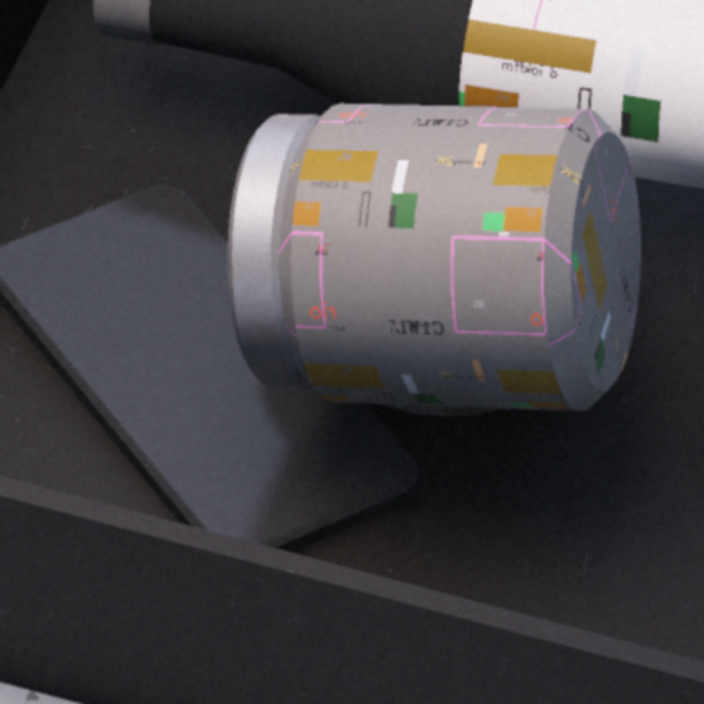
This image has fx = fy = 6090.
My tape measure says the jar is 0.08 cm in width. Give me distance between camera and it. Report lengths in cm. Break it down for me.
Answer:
0.08 cm can't be right, so I'll go by the picture.
Actual size ≈ 8.2 cm
Edge pixels: (429, 405), (439, 106)
Size in pixels = √((439 − 429)² + (405 − 106)²) = 299 px
Distance = focal length × actual size ÷ size in pixels = 6090 × 8.2 ÷ 299 = 167.0 cm
